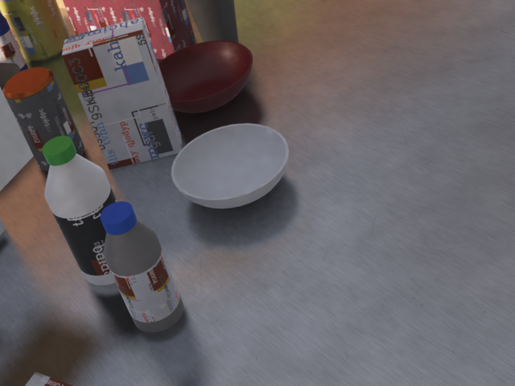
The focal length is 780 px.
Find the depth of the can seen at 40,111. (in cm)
94.1

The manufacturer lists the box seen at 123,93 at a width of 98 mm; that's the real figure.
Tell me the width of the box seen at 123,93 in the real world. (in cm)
9.8

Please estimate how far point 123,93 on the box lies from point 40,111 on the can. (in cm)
11

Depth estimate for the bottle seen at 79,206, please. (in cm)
74.4

